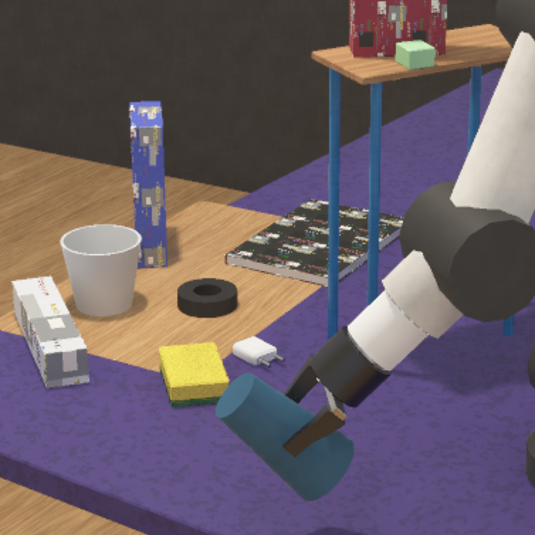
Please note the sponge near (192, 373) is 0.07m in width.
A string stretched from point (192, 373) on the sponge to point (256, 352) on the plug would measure 0.1m.
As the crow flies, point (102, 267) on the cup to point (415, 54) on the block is 0.48m.
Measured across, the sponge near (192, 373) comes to 0.07m.
